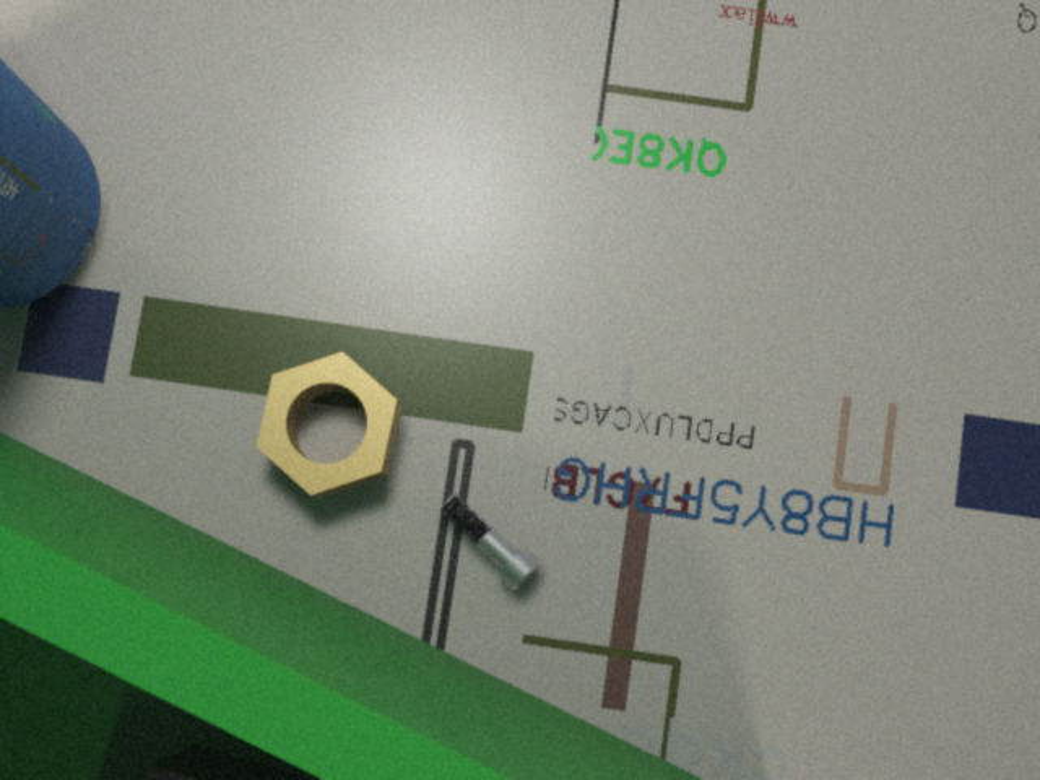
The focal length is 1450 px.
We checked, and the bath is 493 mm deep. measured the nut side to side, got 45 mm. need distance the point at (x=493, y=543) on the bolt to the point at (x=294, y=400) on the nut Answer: It comes to 74 mm.
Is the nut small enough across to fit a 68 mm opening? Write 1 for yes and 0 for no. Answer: 1
